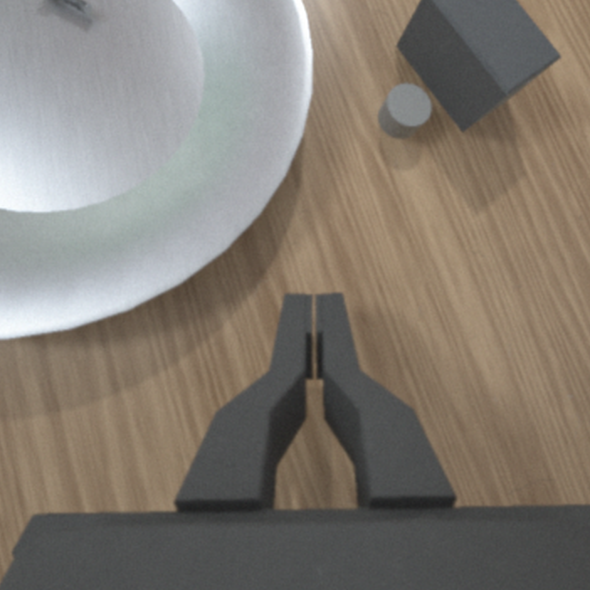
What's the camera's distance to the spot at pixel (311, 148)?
138 millimeters.
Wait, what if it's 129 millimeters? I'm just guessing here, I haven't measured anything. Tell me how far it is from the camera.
138 millimeters.
